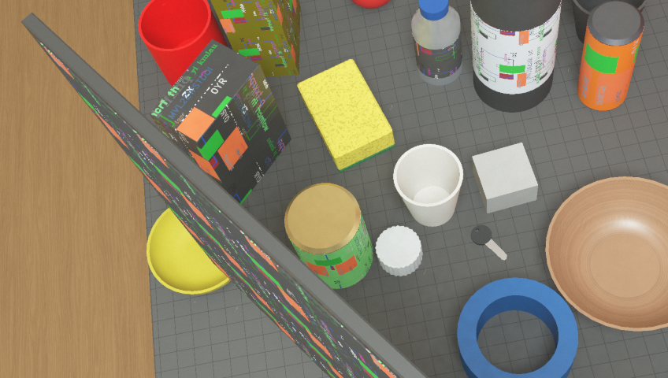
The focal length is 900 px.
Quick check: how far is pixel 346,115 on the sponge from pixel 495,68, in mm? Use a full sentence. The 3D distance between pixel 346,115 on the sponge and pixel 495,68 comes to 168mm.
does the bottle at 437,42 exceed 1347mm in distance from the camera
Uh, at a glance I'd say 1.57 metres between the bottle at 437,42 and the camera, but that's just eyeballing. No.
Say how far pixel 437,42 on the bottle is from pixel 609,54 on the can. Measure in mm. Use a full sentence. The direct distance between pixel 437,42 on the bottle and pixel 609,54 on the can works out to 176mm.
